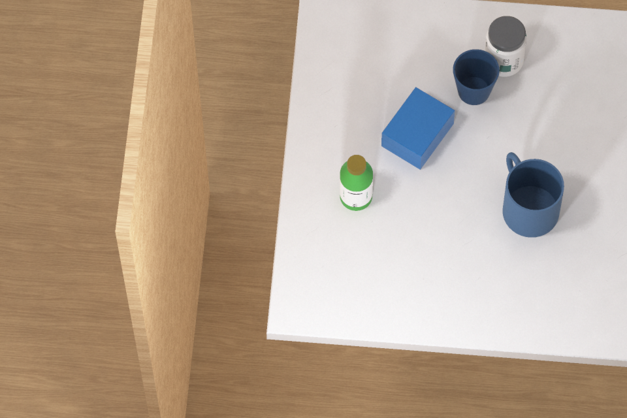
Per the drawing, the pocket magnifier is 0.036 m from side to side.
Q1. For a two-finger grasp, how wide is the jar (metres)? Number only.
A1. 0.06

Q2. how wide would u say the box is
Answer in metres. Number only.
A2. 0.08

